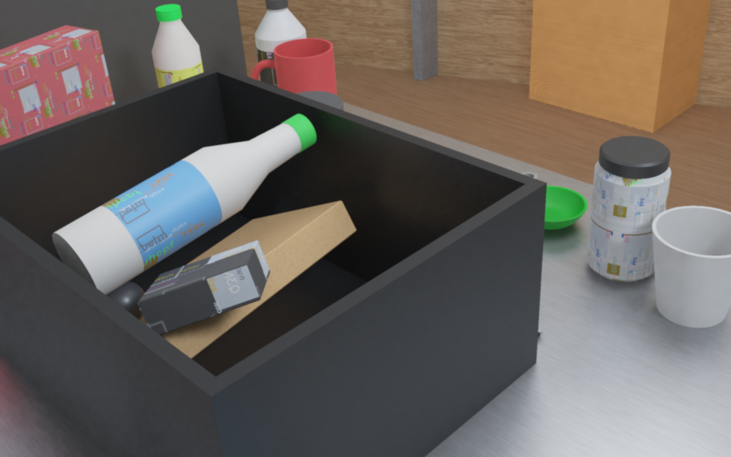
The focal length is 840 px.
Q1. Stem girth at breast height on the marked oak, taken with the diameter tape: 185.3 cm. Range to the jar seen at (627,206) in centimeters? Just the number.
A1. 74.5

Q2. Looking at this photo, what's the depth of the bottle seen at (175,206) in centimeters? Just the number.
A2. 64.9

